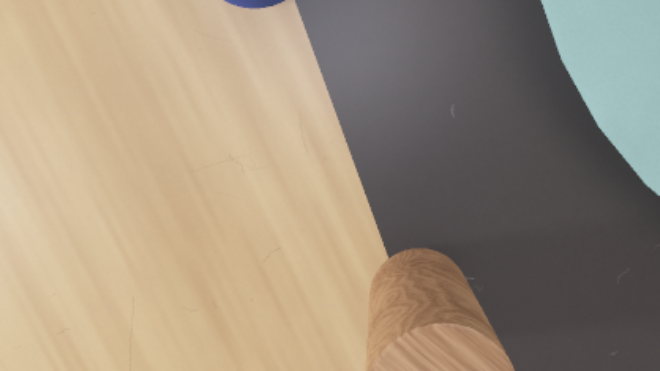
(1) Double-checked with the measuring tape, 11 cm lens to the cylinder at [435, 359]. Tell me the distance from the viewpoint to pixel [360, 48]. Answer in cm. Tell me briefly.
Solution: The depth is 16.7 centimetres.
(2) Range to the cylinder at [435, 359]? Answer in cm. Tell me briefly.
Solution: It's 11 centimetres, as stated.
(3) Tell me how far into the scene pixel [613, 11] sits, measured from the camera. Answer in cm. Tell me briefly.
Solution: 14.4 centimetres.
